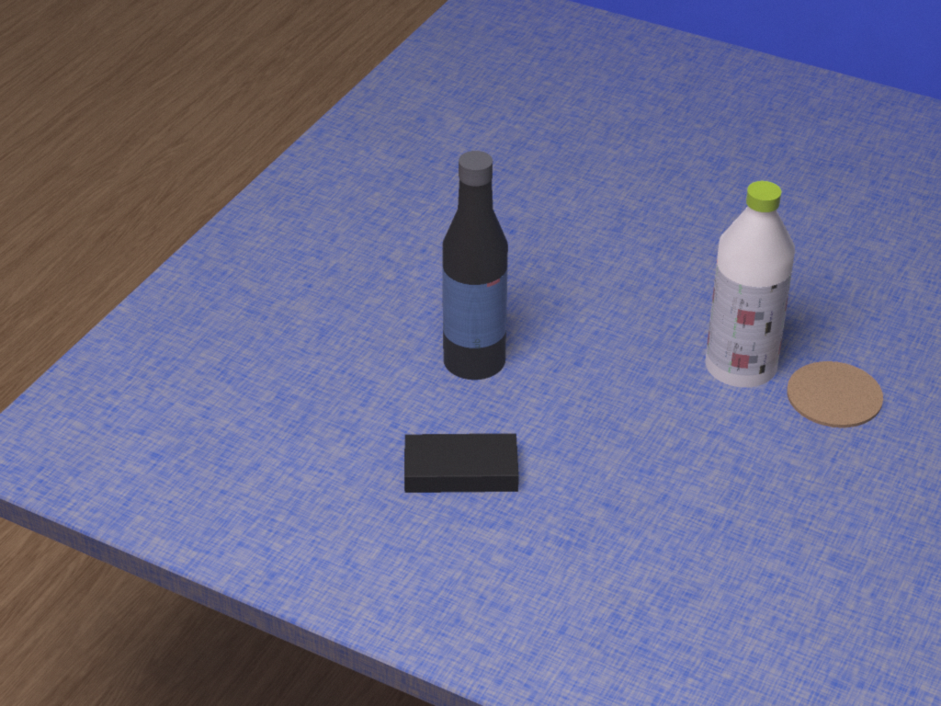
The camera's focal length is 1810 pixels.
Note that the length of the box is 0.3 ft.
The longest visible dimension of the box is 0.3 ft.
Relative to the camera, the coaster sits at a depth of 5.1 ft.
